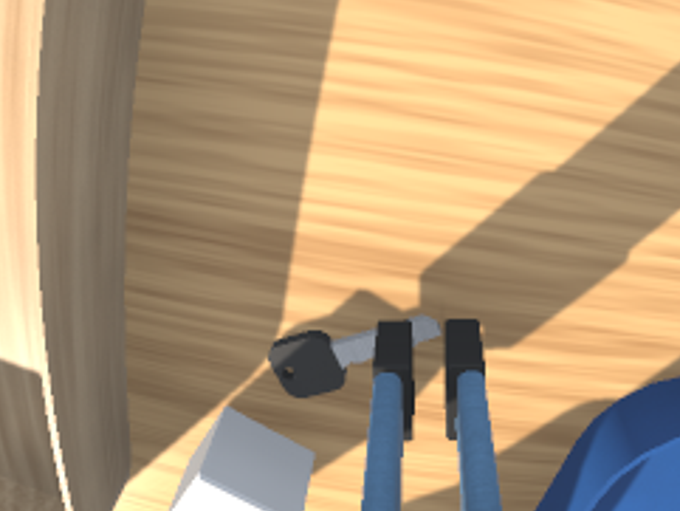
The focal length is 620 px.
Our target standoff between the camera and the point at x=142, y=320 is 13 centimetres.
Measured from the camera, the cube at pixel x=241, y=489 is 15.6 centimetres away.
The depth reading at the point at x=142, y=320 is 17 centimetres.
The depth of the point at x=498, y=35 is 12.5 centimetres.
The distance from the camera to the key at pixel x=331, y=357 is 16.2 centimetres.
